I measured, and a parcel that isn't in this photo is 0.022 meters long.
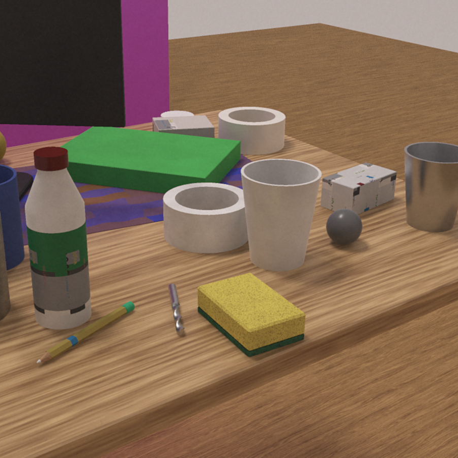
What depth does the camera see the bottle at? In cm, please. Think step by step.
Real size ≈ 17.3 cm
Edge pixels: (50, 146), (63, 328)
Size in the image = √((63 − 50)² + (328 − 146)²) = 182 px
Focal length ≈ 790 px
Distance = focal length × real size / size in the image = 790 × 17.3 / 182 = 75.1 cm
